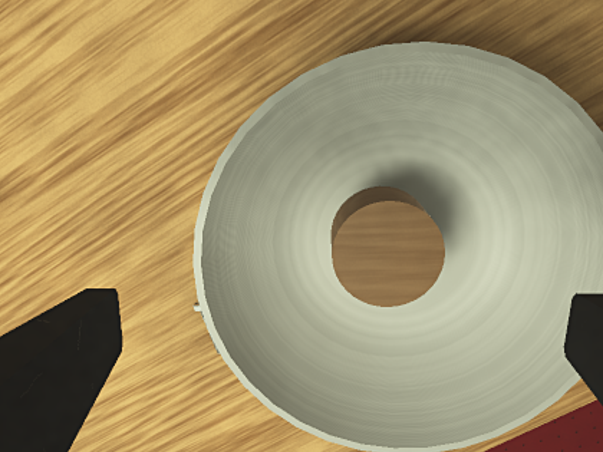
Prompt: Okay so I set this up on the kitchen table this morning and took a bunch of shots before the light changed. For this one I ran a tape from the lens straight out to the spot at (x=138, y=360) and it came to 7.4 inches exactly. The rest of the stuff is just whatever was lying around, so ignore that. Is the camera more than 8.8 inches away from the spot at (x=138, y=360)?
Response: No.

